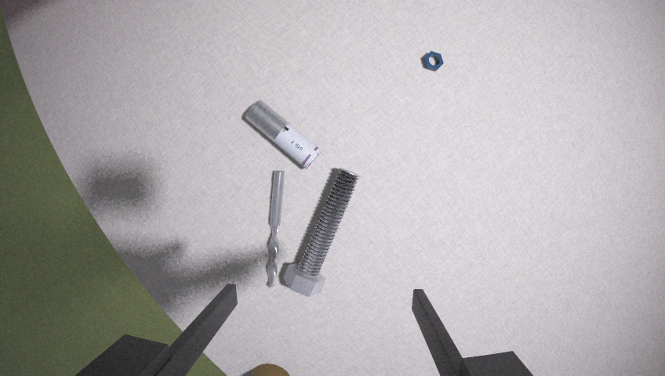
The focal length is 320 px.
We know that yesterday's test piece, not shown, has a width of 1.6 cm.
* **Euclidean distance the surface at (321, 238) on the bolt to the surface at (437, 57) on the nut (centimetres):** 19
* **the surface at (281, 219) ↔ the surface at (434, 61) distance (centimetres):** 20
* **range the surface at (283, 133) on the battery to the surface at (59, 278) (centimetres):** 179
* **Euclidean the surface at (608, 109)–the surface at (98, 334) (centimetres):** 204
